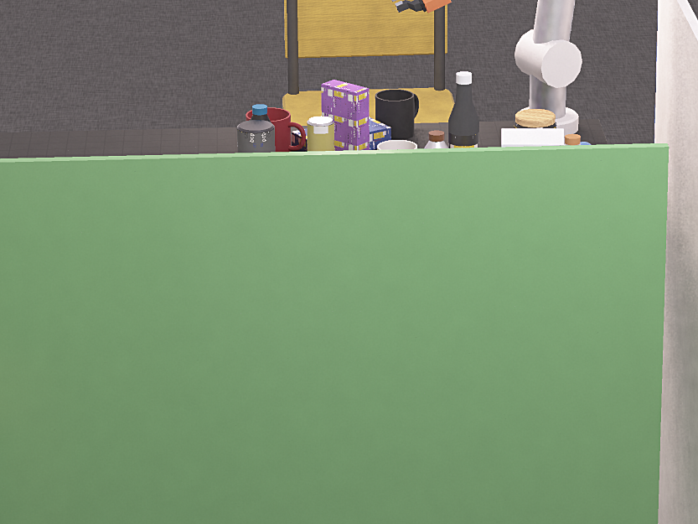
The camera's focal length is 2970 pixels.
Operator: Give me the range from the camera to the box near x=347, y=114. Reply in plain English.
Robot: It's 5.84 m away.
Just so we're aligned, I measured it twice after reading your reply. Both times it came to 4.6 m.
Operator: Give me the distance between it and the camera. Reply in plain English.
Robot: It's 4.6 m away.
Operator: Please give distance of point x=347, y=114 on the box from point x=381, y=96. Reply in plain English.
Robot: Straight line: 0.22 m.
